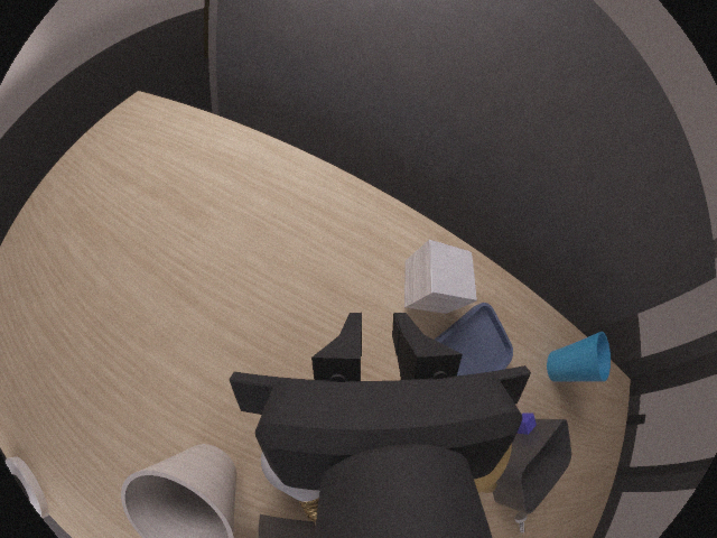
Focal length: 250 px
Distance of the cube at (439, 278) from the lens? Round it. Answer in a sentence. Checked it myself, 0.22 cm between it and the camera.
0.22 cm can't be right. It looks like about 0.22 m.
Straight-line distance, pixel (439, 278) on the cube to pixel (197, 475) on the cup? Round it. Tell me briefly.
approx 0.24 m
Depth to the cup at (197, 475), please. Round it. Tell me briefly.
Depth: 0.09 m.
